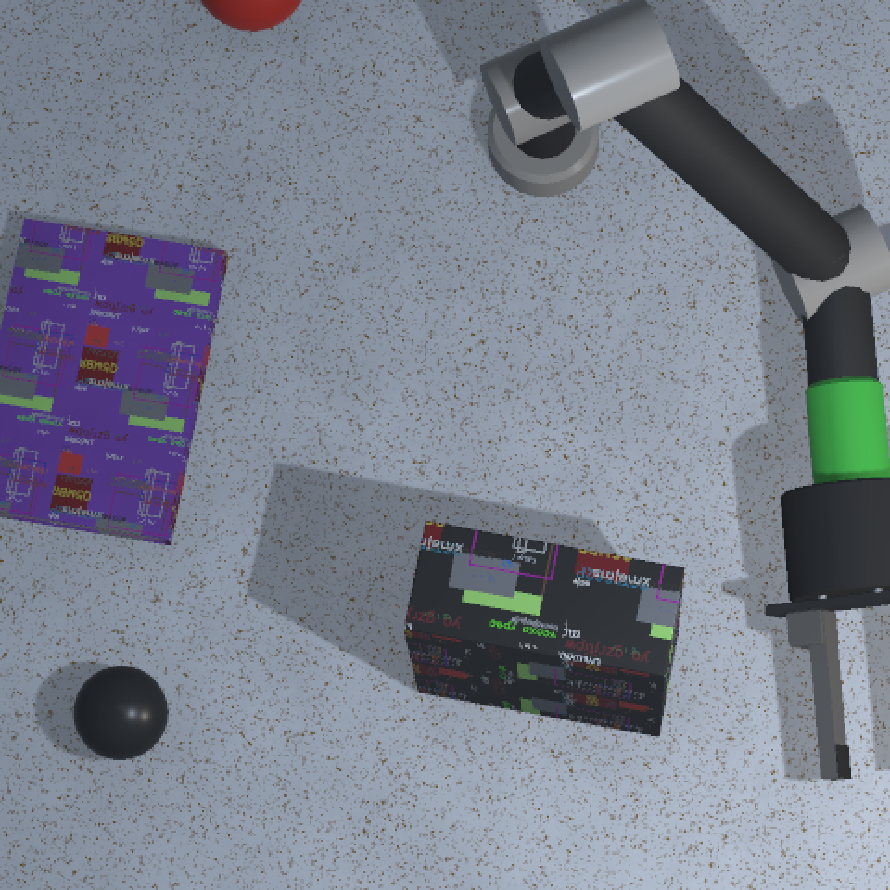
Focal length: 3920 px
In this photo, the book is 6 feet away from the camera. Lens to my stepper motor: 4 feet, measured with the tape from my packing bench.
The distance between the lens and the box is 5 feet.
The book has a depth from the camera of 6 feet.
